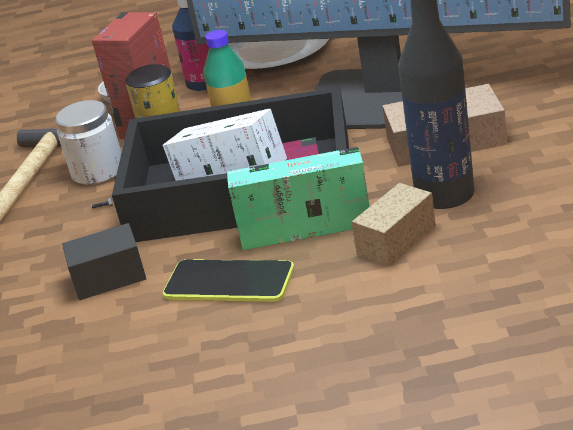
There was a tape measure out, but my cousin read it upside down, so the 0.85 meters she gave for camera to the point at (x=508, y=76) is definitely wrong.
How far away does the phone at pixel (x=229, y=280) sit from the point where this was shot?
1.34 meters.
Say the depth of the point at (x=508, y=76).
1.66 meters.
